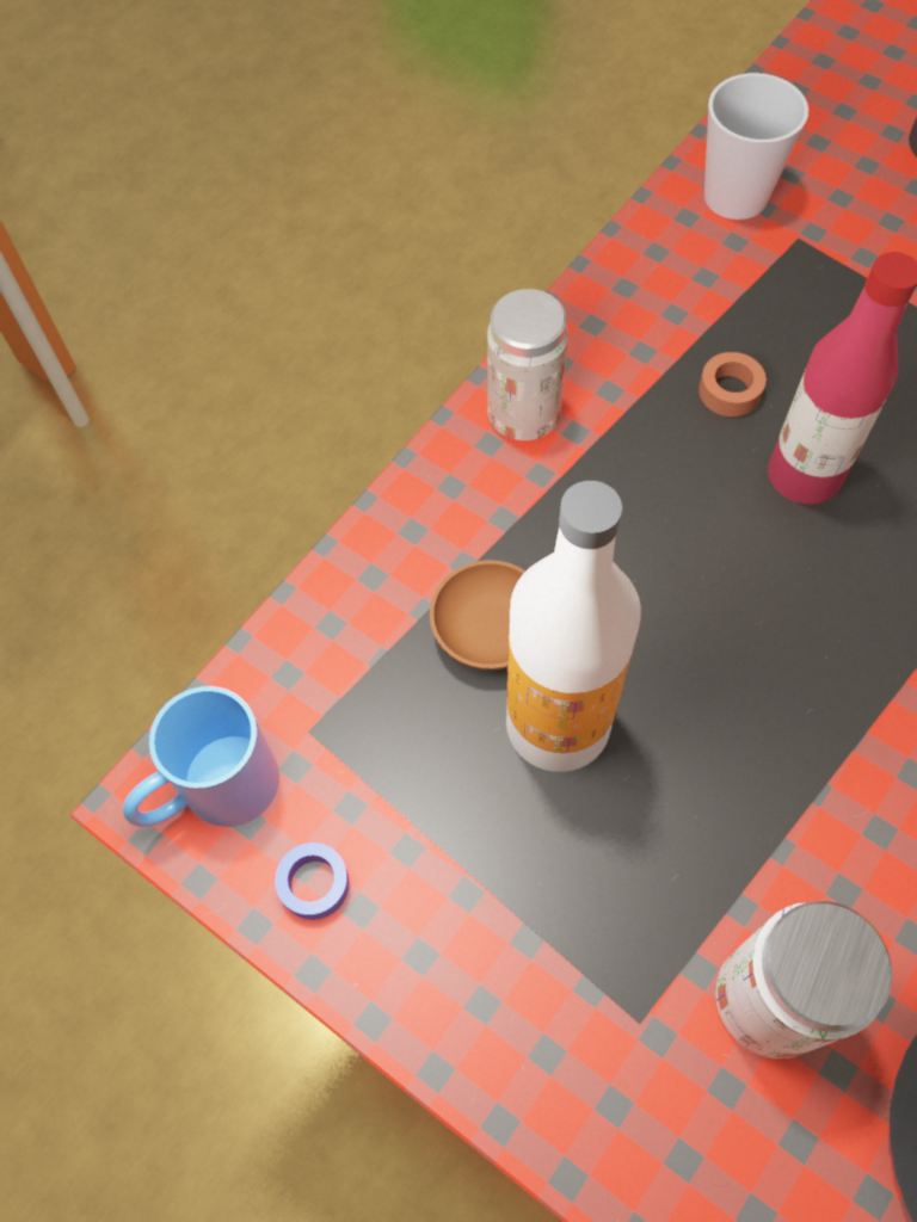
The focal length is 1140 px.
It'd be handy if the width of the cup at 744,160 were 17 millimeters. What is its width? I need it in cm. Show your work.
Distance ≈ 97.9 cm
Endpoints: (708, 127), (784, 163)
Span in the image = √((784 − 708)² + (163 − 127)²) = 84 px
Real span = distance × span in the image ÷ focal length = 97.9 × 84 ÷ 1140 = 7.2 cm
